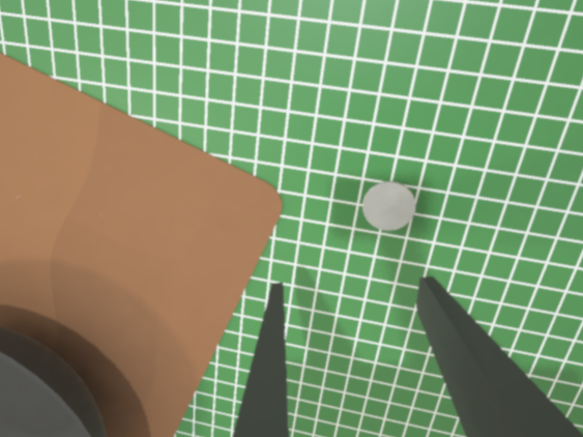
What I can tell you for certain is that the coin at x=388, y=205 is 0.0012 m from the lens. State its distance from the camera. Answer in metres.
It looks closer to 0.162 m, so I'd double-check that 0.0012 m.
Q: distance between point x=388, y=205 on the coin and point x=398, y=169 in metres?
0.014 m
